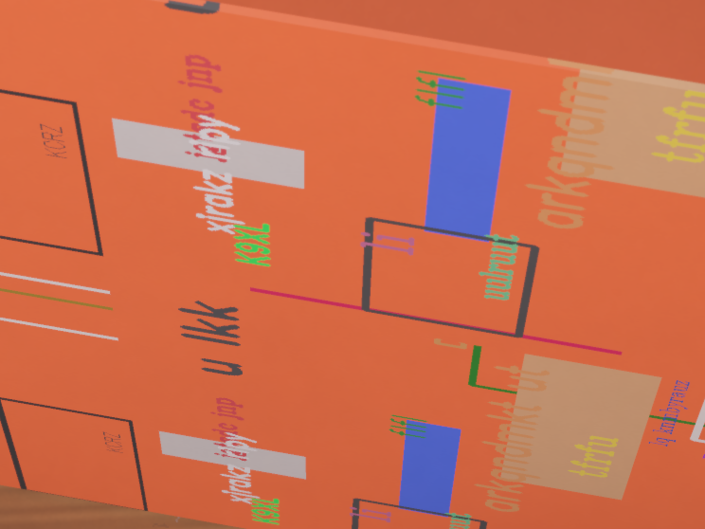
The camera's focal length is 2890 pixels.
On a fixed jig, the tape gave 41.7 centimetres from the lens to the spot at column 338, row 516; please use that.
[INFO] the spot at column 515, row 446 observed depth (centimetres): 37.5
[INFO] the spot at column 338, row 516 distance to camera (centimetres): 41.7
